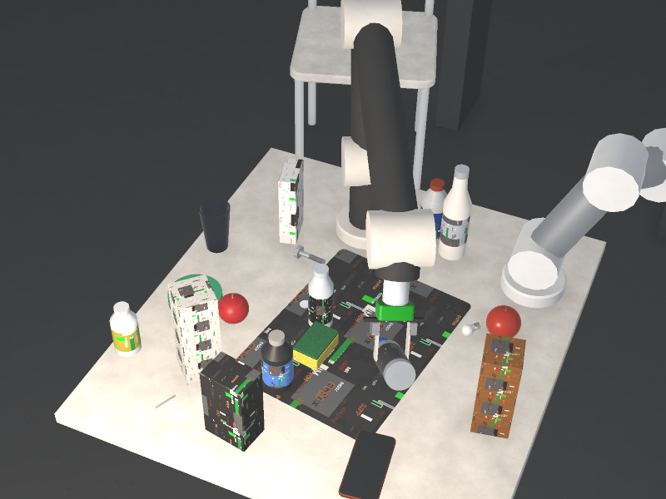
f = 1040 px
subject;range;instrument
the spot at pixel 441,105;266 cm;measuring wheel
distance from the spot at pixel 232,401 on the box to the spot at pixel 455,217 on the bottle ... 49 cm.
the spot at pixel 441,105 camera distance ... 266 cm.
